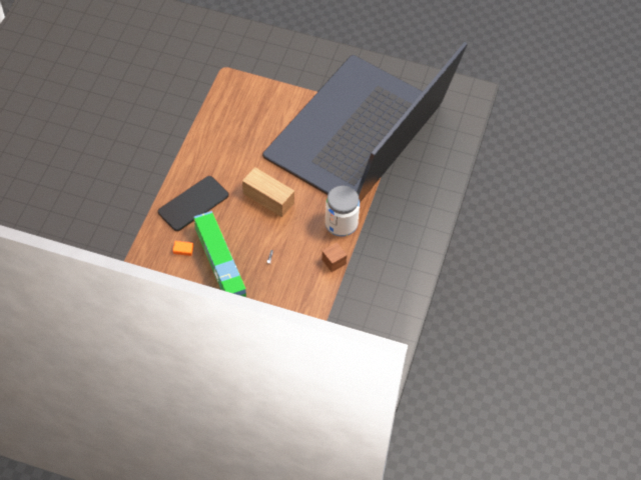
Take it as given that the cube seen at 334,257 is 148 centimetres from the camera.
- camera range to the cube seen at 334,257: 148 centimetres.
